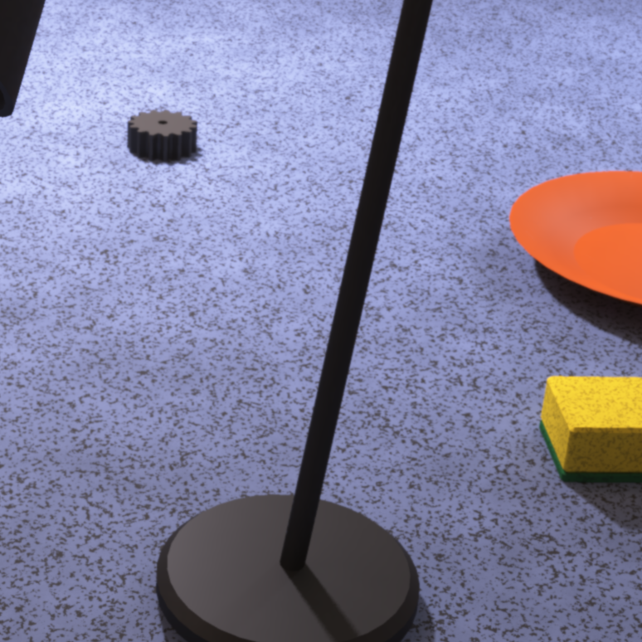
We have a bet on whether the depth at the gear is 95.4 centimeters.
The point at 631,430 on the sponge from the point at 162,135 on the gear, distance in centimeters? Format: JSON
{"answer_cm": 48.5}
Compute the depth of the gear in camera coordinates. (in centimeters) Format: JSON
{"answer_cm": 118}
